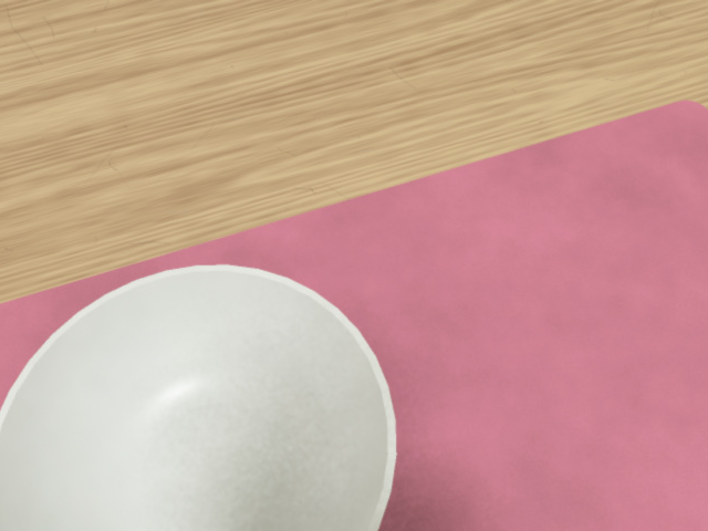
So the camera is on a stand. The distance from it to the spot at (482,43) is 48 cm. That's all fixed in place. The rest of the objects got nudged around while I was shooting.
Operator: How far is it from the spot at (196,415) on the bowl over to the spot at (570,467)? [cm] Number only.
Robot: 17.7
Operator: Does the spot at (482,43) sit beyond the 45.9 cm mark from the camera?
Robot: Yes
